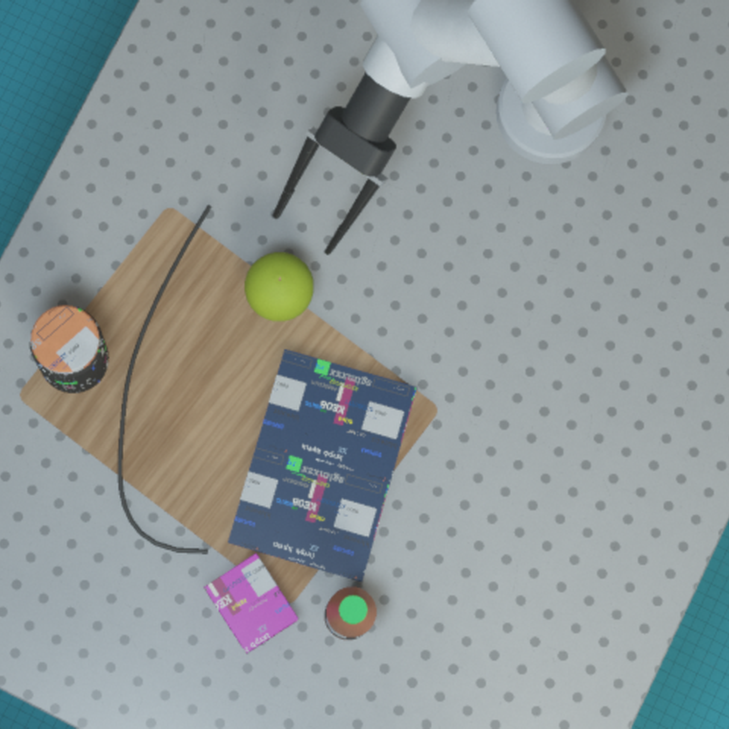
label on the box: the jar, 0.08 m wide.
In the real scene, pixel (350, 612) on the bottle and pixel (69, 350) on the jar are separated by 0.43 m, point to point.
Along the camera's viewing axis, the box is 2.53 m out.
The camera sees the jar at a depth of 2.47 m.
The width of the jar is 0.08 m.
